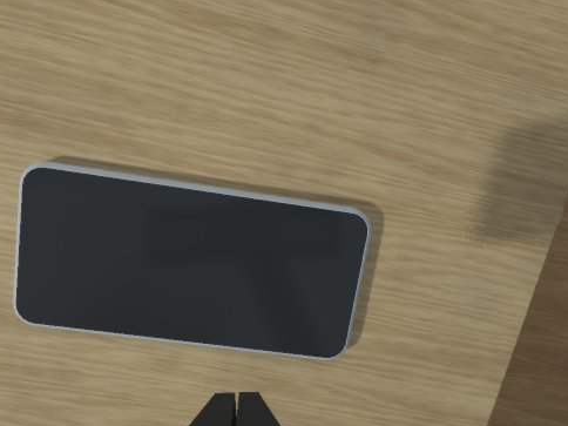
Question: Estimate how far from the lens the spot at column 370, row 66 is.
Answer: 19.9 cm

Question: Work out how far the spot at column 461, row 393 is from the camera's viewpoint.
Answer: 23 cm

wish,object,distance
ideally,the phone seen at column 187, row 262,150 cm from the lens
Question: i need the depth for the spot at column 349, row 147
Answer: 20.4 cm

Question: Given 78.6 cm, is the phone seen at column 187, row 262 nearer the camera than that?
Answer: yep

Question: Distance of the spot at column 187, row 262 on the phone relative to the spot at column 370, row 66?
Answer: 11.6 cm

